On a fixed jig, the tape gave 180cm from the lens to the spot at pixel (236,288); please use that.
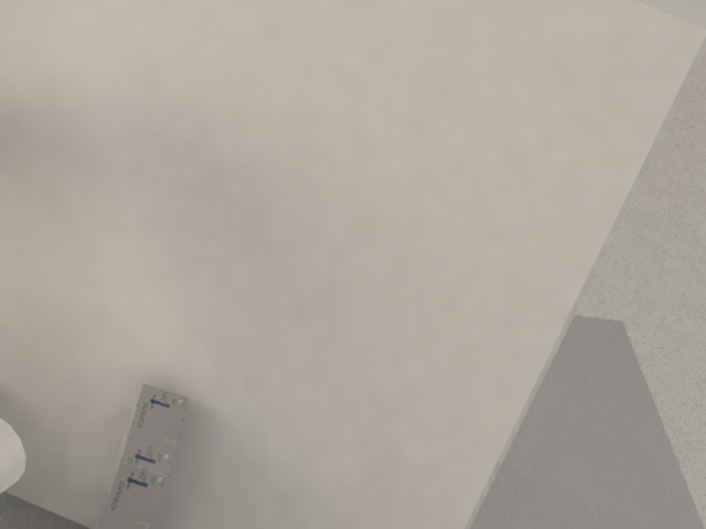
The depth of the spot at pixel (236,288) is 180cm.
